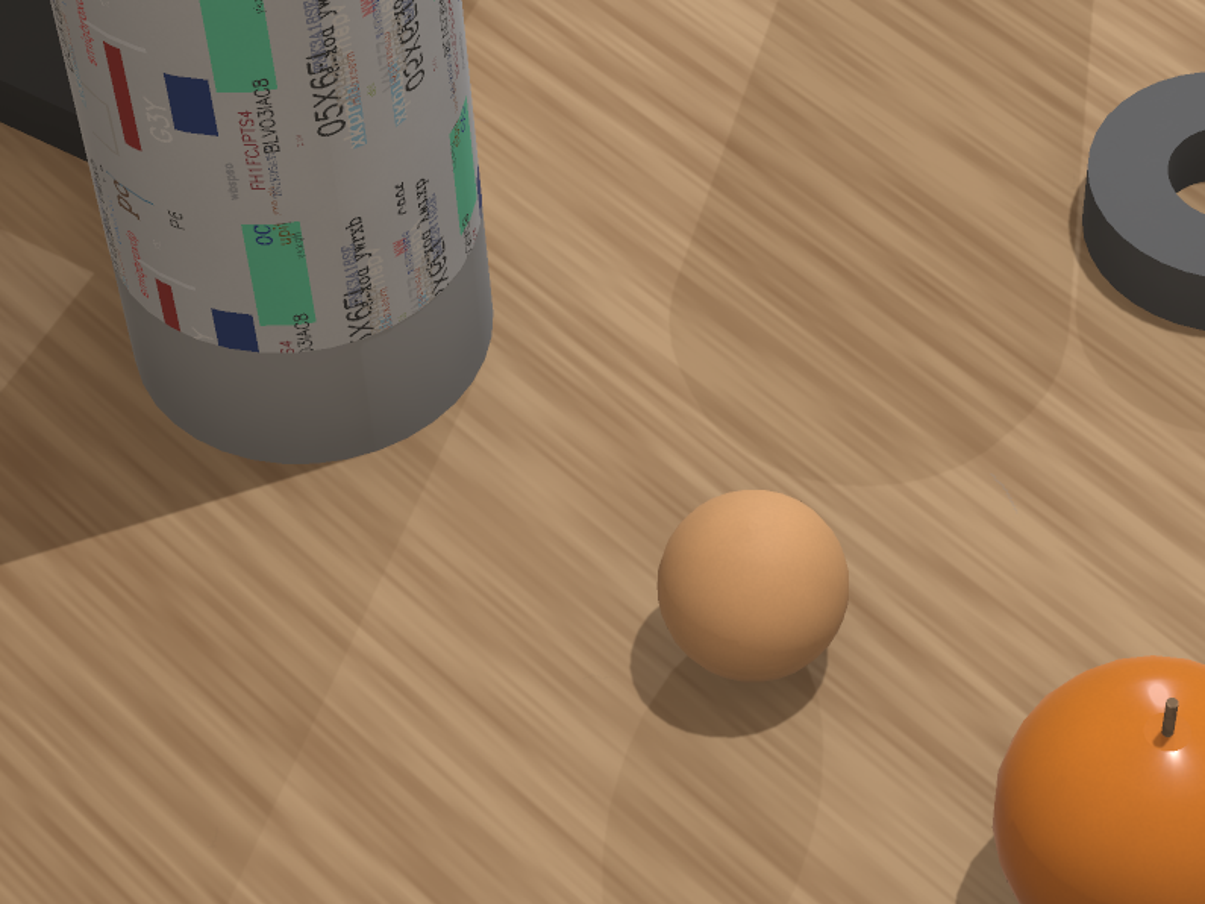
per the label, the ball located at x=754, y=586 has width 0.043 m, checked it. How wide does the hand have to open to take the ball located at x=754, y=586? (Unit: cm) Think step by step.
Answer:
Real span = 4.3 cm (given)
Answer: 4.3 cm
